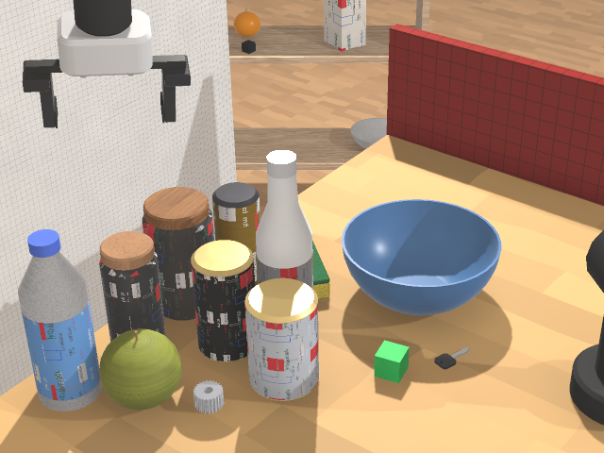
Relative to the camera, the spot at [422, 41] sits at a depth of 1.505 m.
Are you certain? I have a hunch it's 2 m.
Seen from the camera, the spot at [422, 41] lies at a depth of 1.505 m.
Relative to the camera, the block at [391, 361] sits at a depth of 1.115 m.
